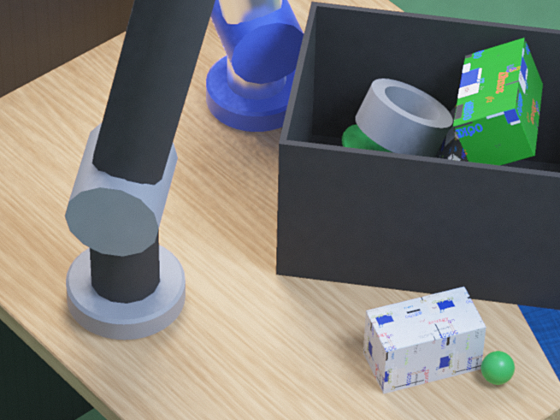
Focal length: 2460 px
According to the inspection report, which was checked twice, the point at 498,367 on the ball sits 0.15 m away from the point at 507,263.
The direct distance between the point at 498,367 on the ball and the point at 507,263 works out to 0.15 m.
